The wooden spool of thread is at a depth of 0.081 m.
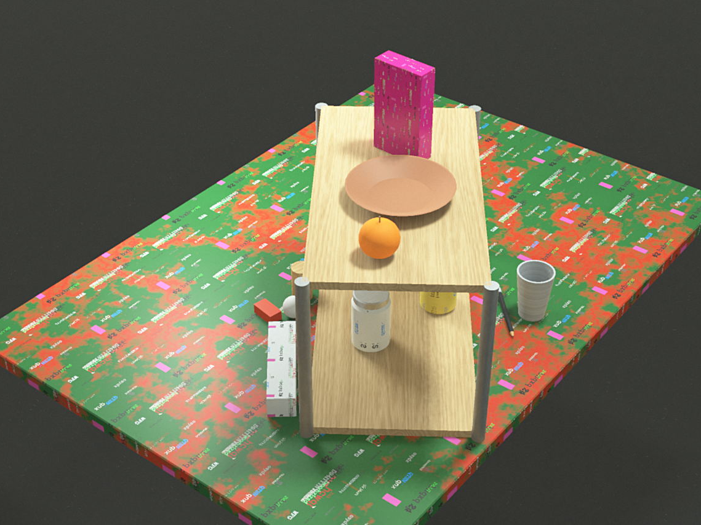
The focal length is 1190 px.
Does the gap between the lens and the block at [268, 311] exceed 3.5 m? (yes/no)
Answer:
No.
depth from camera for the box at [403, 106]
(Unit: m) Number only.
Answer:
1.92
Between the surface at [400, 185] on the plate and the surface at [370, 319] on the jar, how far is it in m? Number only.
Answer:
0.24
